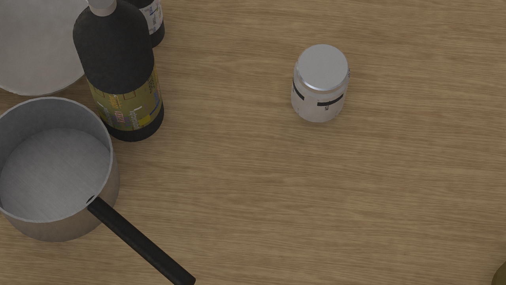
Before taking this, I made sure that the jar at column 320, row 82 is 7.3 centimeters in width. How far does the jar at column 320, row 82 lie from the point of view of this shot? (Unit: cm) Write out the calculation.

Actual span = 7.3 cm (given)
Edges: (292, 80), (347, 86)
Span in the image = √((347 − 292)² + (86 − 80)²) = 55 px
Focal length ≈ 940 px
Distance from the camera = focal length × actual span ÷ span in the image = 940 × 7.3 ÷ 55 = 124.8 cm
